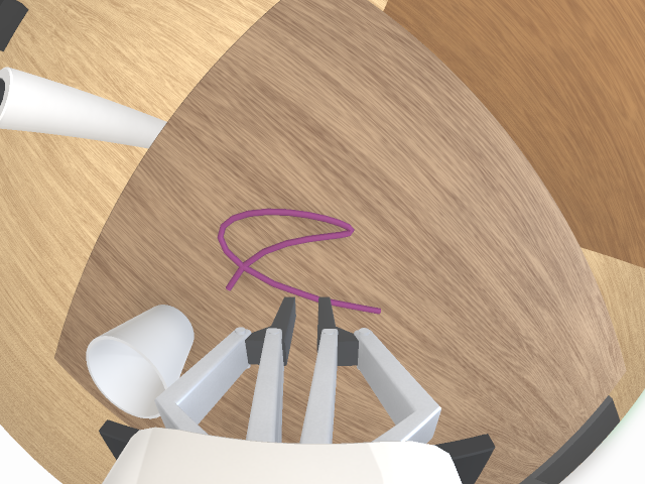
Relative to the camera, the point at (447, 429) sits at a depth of 32.6 centimetres.
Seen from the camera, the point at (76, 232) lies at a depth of 116.6 centimetres.
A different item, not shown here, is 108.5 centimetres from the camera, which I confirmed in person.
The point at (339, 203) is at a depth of 26.1 centimetres.
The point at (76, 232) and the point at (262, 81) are 154.7 centimetres apart.
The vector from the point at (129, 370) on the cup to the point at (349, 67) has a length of 35.8 centimetres.
